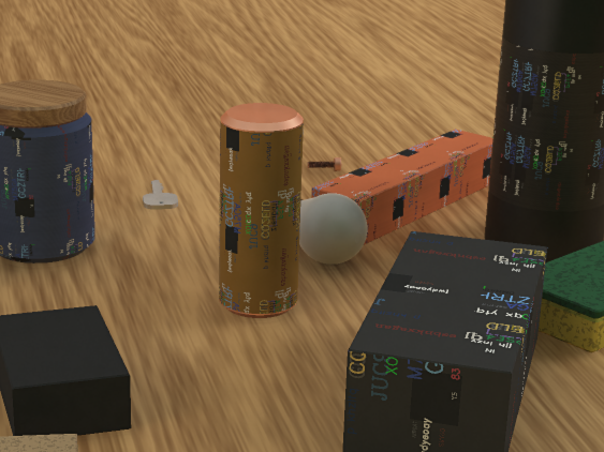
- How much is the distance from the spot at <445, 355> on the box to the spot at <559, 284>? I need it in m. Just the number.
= 0.204
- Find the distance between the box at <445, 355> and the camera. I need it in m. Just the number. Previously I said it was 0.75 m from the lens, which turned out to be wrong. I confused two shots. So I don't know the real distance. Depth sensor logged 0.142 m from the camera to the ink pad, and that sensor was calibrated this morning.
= 0.755
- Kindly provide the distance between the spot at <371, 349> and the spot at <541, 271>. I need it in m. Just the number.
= 0.162
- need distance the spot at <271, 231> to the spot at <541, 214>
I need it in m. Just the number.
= 0.225
